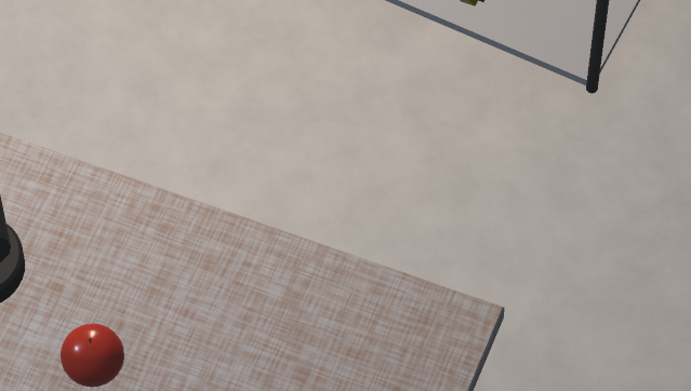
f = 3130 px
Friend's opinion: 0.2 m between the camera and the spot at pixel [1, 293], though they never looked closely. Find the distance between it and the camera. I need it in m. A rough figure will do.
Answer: ~3.4 m
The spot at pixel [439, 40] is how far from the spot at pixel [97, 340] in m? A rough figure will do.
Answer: ~1.4 m
